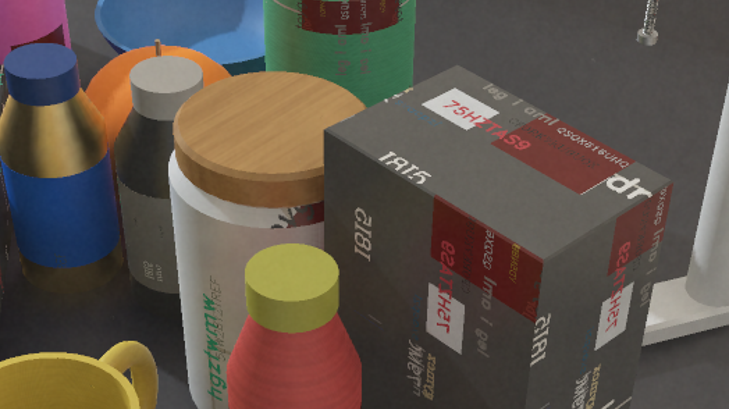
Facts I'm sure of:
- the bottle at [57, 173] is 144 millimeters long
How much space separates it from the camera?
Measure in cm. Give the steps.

Physical size ~ 14.4 cm (your figure)
Opposite edges: (35, 43), (80, 291)
Apparent size = sqrt((80 - 35)**2 + (291 - 43)**2) = 252 px
Focal length ~ 1410 px
Depth = focal length * physical size / apparent size = 1410 * 14.4 / 252 = 80.6 cm
